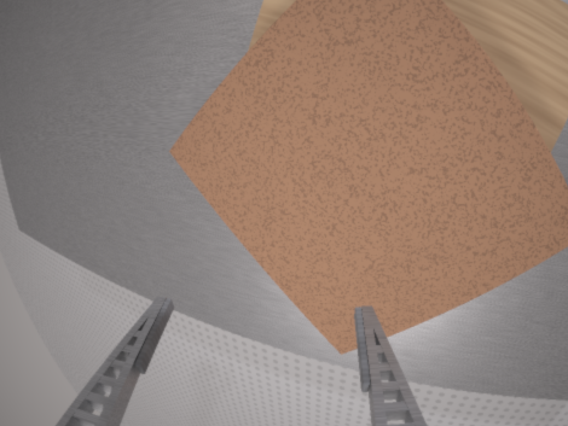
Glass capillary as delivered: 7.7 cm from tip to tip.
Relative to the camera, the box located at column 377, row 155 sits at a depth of 21.4 cm.
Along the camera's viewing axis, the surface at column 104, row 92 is 35.3 cm out.
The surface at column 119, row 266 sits 48 cm from the camera.
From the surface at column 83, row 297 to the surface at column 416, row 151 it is 260.9 cm.
